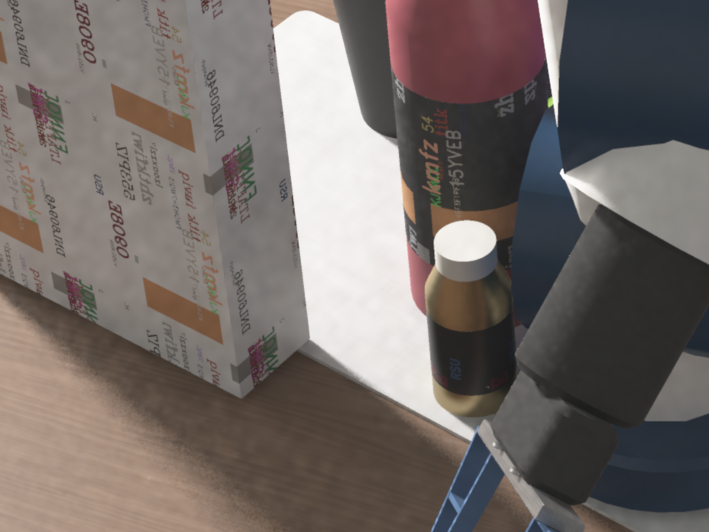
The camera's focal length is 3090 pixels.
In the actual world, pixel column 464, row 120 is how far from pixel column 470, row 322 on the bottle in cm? about 9.7 centimeters
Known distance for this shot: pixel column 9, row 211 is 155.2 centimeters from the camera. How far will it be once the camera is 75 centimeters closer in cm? 80.2 centimeters
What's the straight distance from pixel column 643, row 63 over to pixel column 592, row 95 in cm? about 2.1 centimeters
